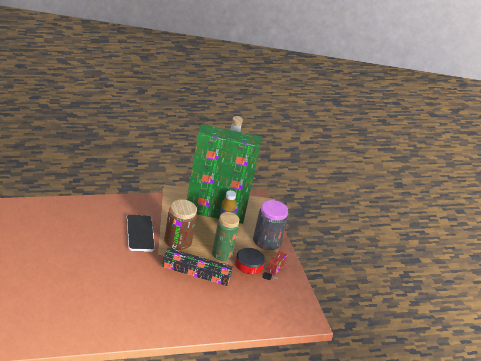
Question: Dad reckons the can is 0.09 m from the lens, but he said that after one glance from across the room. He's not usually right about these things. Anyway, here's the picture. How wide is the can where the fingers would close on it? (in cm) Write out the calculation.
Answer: Depth ≈ 287.7 cm
Edges: (236, 257), (264, 264)
Span in the image = √((264 − 236)² + (264 − 257)²) = 29 px
Focal length ≈ 990 px
Real span = depth × span in the image ÷ focal length = 287.7 × 29 ÷ 990 = 8.4 cm
